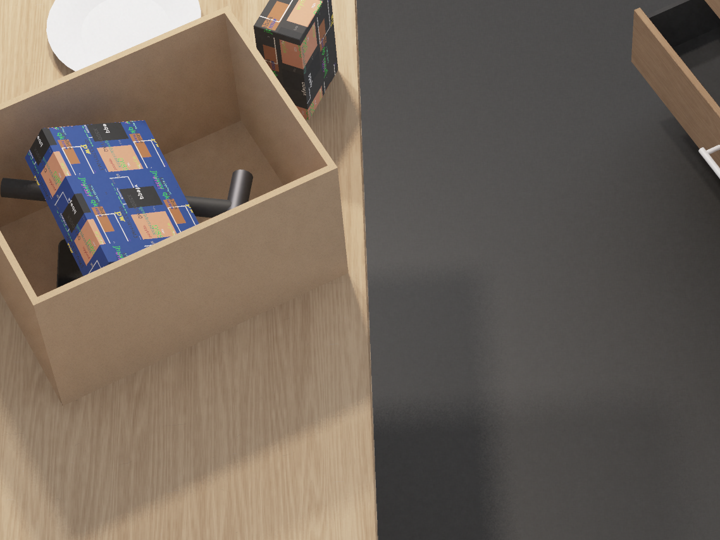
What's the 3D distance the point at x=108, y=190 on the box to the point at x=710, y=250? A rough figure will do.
Looks like 5 ft.
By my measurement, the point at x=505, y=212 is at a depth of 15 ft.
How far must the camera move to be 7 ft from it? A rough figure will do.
That comes to 8 ft.
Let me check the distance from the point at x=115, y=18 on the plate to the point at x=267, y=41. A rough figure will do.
1 ft
